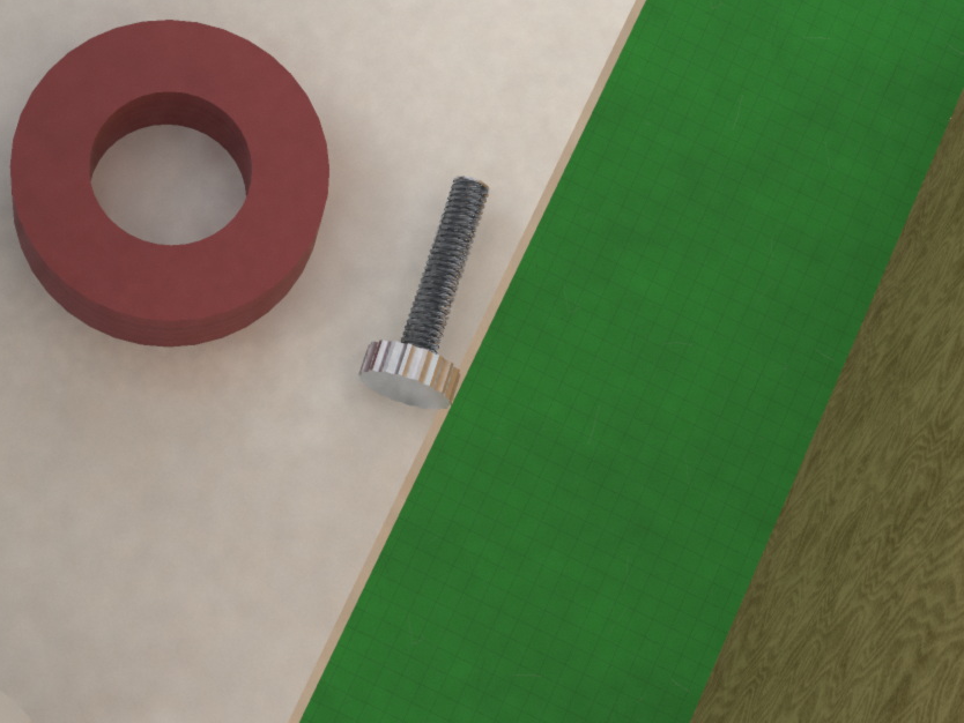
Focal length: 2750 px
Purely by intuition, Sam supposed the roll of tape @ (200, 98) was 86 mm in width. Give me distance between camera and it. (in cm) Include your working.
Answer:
Physical span ≈ 6.2 cm
Edge pixels: (12, 183), (327, 183)
Span in the image = 327 − 12 = 315 px
Depth = focal length × physical span / span in the image = 2750 × 6.2 / 315 = 54.1 cm
